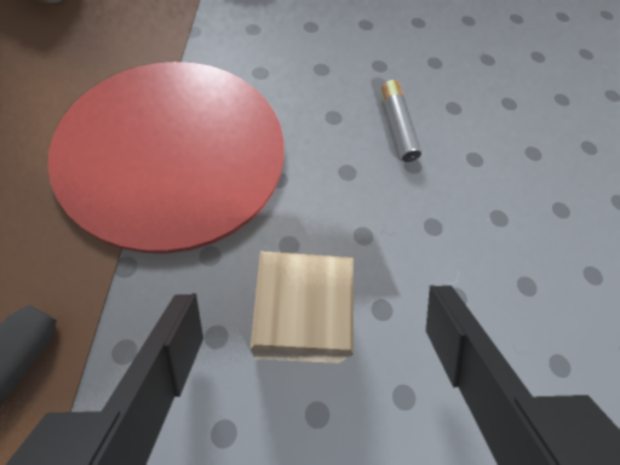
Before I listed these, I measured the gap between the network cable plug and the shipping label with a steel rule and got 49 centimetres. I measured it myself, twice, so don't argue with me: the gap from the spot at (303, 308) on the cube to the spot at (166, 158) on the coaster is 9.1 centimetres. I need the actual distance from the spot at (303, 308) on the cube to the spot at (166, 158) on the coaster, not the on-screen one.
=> I get 9.1 centimetres.
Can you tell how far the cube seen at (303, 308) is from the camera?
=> 11.2 centimetres.
